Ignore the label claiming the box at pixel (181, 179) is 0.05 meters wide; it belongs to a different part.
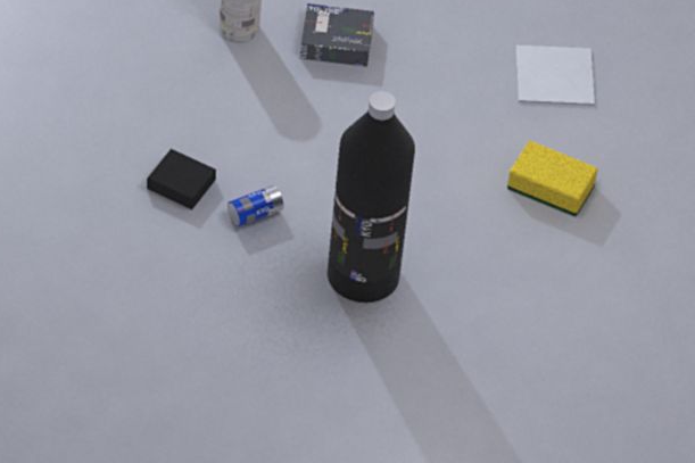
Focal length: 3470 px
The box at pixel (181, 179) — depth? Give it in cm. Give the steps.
Real span: about 7.0 cm
Endpoints: (156, 167), (206, 190)
Apparent span = sqrt((206 - 156)^2 + (190 - 167)^2) = 55 px
Depth = focal length * real span / apparent span = 3470 * 7.0 / 55 = 441.6 cm
